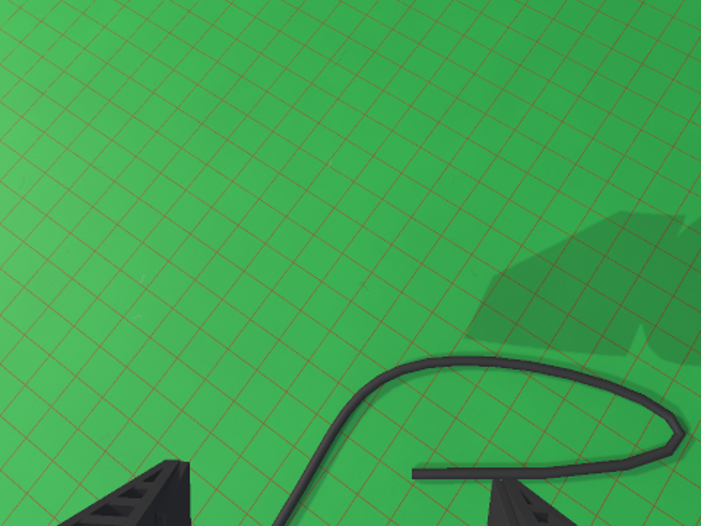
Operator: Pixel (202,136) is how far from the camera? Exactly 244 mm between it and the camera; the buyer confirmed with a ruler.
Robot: 244 mm
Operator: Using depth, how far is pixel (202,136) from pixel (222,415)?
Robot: 107 mm
